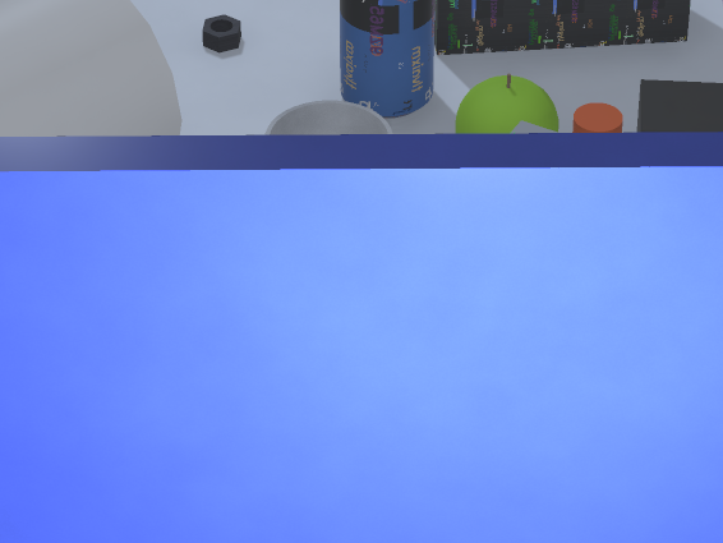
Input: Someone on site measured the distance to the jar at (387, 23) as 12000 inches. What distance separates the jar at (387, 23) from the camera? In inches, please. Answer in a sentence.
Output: About 70.7 inches, going by the photo. Is 12000 inches a typo?
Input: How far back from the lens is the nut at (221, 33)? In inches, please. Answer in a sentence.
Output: I'd say 75.2 inches.
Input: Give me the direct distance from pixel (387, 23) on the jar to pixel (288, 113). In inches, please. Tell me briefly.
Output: Around 4.4 inches.
